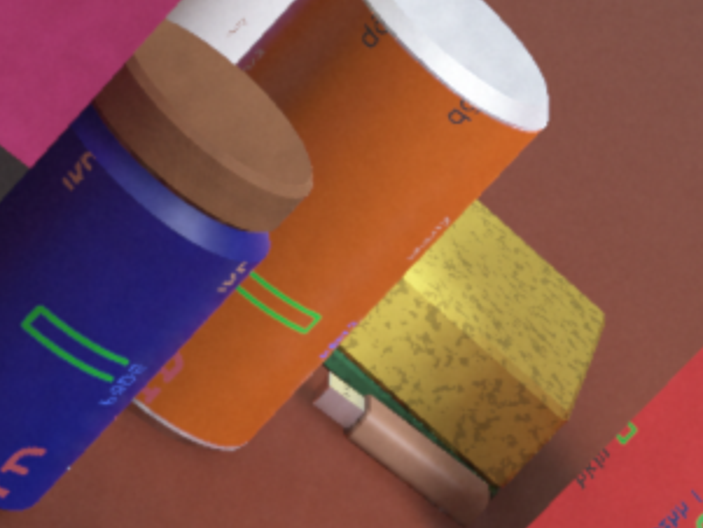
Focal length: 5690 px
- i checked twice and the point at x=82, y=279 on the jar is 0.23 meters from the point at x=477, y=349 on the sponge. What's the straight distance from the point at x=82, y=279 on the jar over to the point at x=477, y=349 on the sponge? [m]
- 0.23 meters
